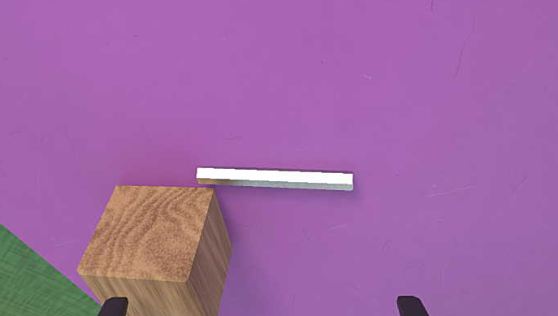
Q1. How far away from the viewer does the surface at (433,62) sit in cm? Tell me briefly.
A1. The surface at (433,62) sits about 12 centimeters away.

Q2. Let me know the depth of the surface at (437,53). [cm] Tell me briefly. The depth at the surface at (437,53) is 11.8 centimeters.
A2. 11.8 centimeters.

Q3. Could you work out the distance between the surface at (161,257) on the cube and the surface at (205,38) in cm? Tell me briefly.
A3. Straight line: 6.9 centimeters.

